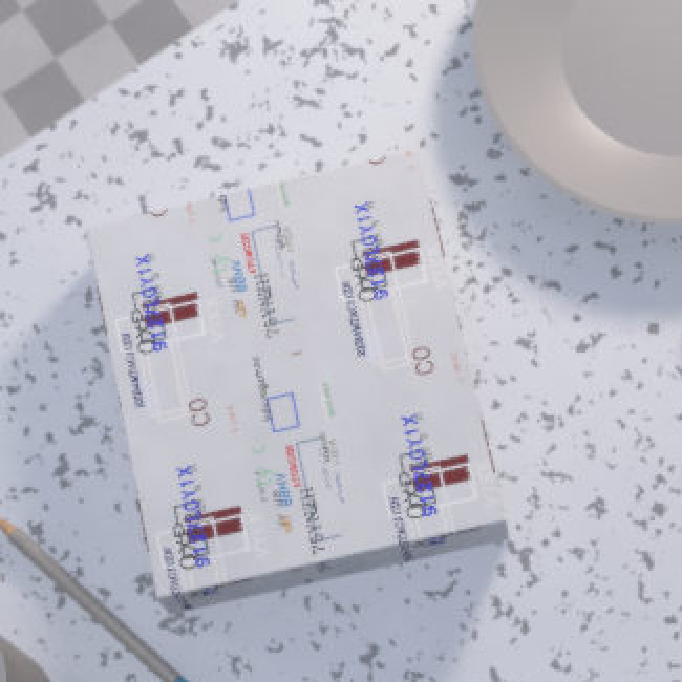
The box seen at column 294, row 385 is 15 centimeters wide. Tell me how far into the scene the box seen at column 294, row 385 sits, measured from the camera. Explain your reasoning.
True size ≈ 15.0 cm (given)
Endpoints: (122, 423), (465, 343)
Size in the image = √((465 − 122)² + (423 − 343)²) = 352 px
Focal length ≈ 2350 px
Distance = focal length × true size / size in the image = 2350 × 15.0 / 352 = 100.1 cm
